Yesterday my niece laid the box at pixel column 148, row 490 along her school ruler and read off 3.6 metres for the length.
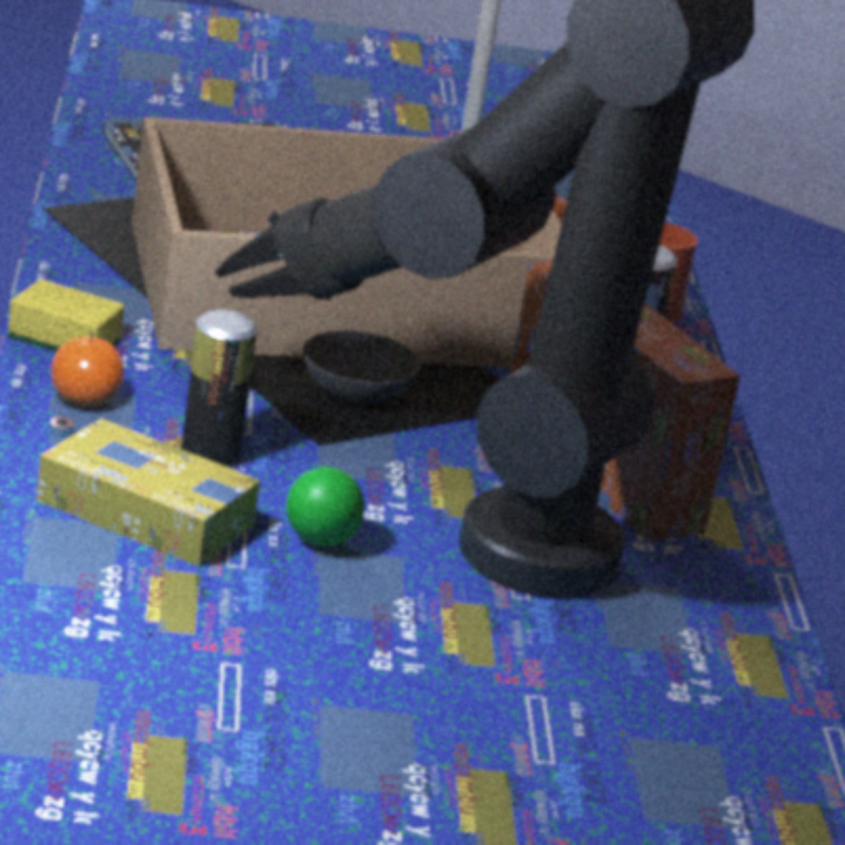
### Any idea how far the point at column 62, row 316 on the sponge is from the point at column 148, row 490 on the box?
0.34 metres

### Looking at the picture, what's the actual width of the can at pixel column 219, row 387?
0.05 metres

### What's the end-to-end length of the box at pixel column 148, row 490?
It looks closer to 0.18 metres, so I'd double-check that 3.6 metres.

